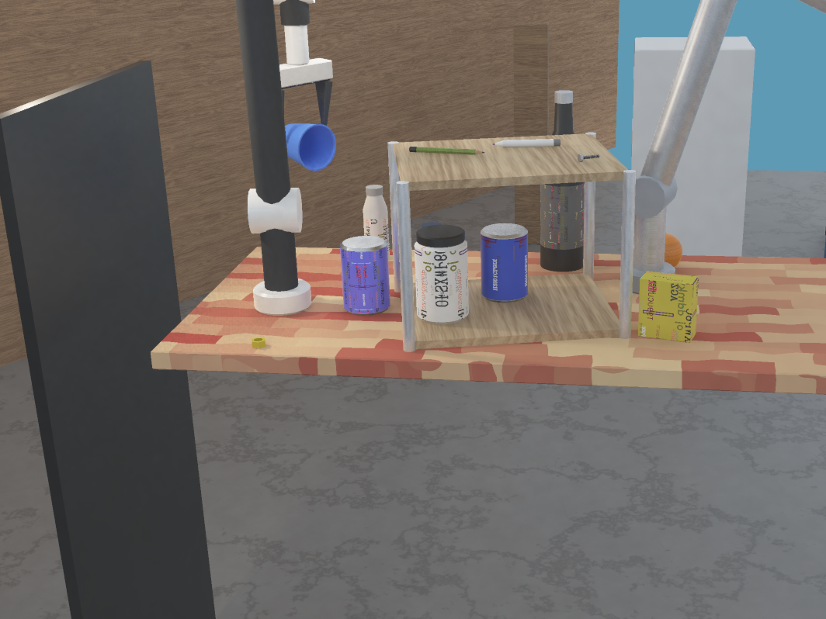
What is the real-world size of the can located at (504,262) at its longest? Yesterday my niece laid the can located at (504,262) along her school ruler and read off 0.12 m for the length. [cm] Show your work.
Physical size ≈ 12.0 cm (as stated)
No estimate is needed, so the answer is 12.0 cm.
